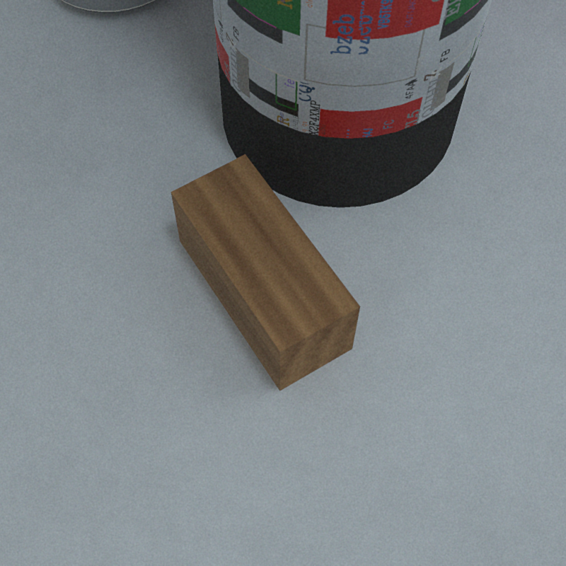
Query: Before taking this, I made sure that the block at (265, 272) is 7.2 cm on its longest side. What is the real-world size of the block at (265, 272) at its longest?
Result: Using the given value, 7.2 cm.
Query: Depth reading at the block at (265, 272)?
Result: It's 26.5 cm away.
